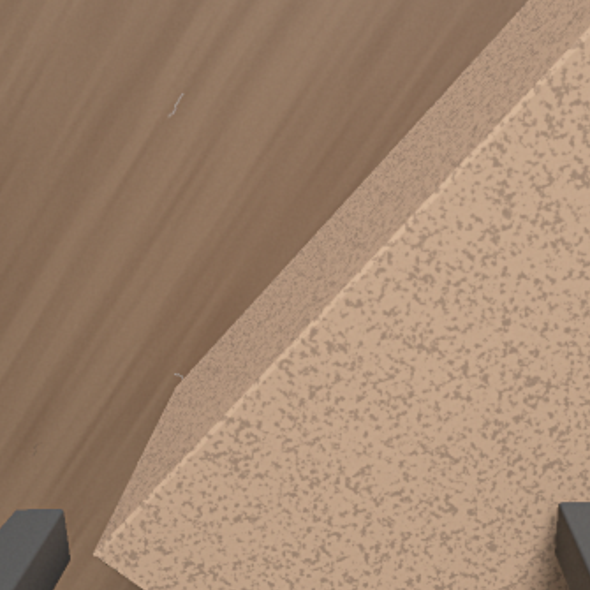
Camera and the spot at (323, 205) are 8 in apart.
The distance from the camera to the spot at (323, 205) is 8 in.
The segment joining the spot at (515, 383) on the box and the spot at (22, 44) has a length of 6 in.
